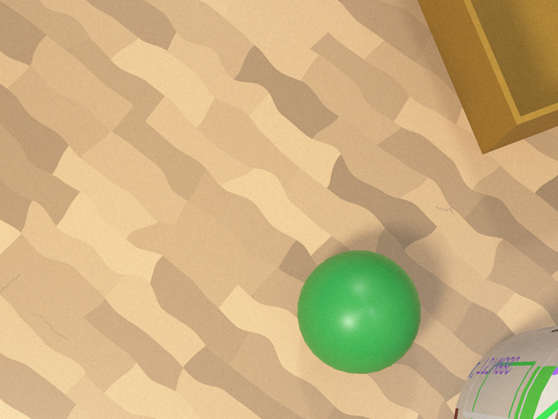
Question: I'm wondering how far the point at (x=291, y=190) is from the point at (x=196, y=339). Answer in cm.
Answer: About 6.1 centimetres apart.

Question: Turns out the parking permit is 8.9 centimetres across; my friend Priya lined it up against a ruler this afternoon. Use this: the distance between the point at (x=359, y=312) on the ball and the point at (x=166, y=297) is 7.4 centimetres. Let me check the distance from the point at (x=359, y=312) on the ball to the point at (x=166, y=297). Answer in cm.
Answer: I get 7.4 centimetres.

